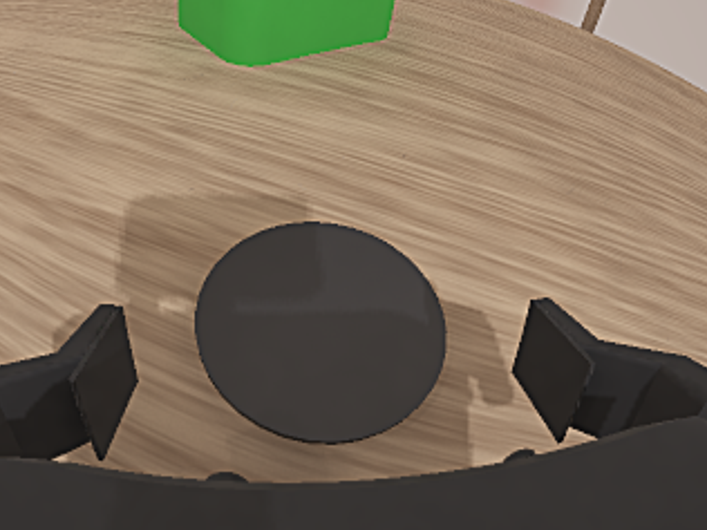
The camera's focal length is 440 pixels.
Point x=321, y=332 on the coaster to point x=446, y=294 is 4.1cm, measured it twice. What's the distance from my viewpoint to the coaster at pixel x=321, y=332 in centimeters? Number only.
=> 11
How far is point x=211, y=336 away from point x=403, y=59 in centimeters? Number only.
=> 19.1
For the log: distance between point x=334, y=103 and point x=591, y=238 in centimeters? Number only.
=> 12.2
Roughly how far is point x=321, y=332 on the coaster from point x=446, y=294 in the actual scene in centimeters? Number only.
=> 4.1
